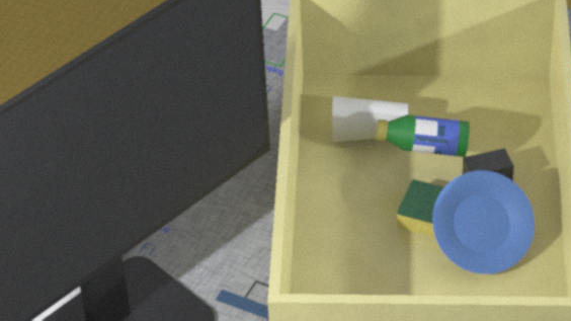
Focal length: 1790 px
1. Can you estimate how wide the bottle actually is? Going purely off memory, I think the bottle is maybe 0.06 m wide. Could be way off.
0.05 m
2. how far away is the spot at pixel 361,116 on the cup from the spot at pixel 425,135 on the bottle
0.12 m
